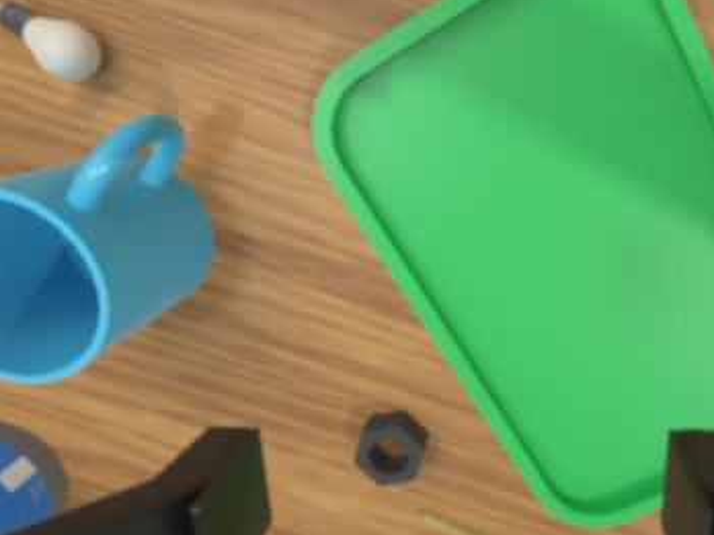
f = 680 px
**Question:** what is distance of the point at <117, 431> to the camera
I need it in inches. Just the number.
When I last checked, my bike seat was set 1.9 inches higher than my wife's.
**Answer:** 15.2

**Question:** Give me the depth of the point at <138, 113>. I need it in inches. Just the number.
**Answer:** 13

